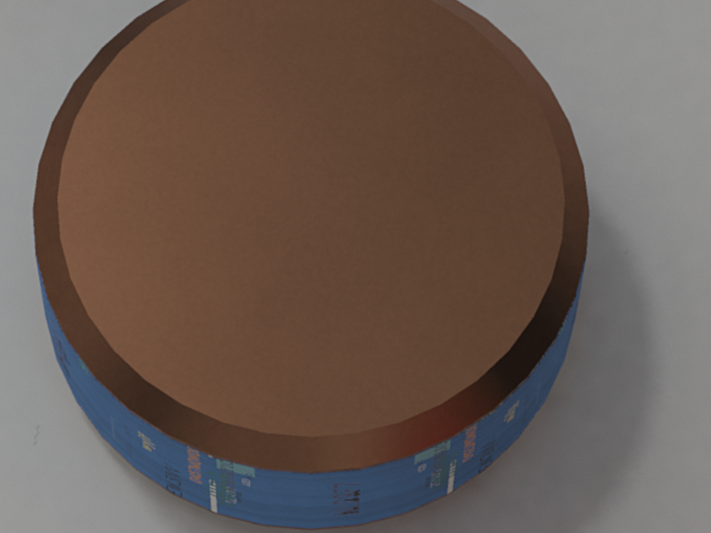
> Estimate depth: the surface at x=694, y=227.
About 0.63 m
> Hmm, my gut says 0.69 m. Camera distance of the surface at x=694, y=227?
About 0.63 m
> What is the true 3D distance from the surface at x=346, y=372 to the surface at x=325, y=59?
About 0.05 m
